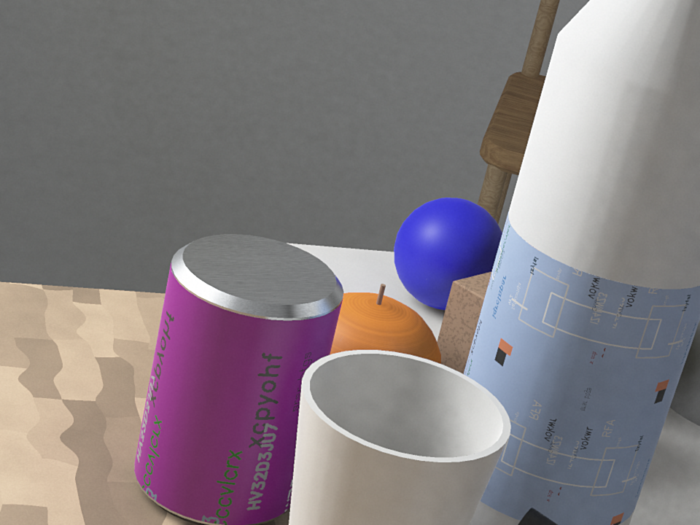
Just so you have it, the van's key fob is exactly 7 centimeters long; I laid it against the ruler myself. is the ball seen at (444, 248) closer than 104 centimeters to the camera yes
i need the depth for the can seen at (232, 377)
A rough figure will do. 62 centimeters, roughly.
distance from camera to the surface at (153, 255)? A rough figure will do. Estimated at 255 centimeters.
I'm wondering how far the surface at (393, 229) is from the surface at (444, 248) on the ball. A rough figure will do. About 202 centimeters.
